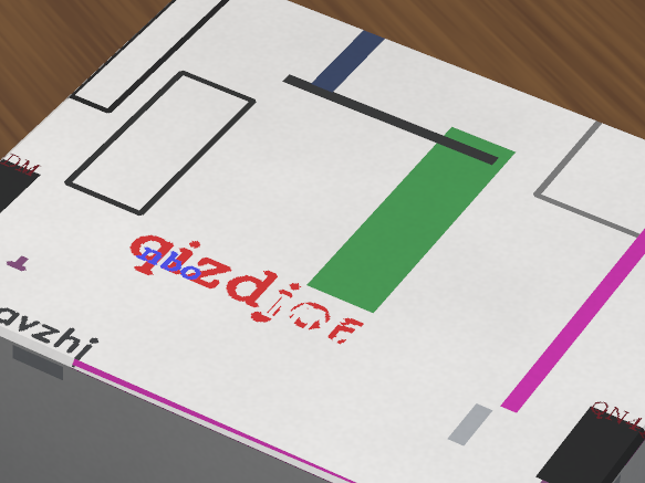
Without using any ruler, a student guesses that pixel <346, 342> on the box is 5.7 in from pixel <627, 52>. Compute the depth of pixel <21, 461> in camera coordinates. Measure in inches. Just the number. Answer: 16.8
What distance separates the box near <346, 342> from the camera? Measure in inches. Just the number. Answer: 16.4
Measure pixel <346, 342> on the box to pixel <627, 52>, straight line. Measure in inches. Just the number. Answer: 4.5
